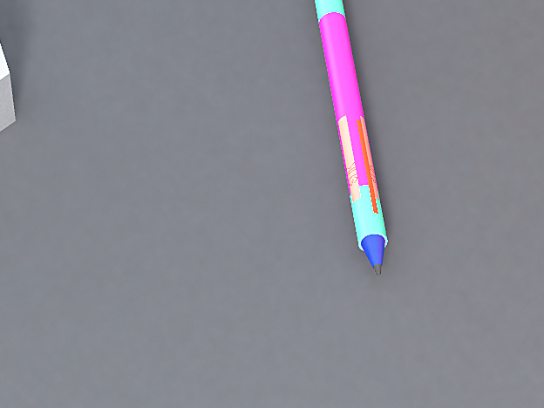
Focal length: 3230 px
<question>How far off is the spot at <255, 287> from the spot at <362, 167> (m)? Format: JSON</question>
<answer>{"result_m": 0.043}</answer>
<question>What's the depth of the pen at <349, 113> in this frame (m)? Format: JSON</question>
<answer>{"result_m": 0.808}</answer>
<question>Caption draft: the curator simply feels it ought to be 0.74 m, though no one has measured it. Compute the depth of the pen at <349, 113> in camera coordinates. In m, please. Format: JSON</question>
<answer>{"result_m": 0.808}</answer>
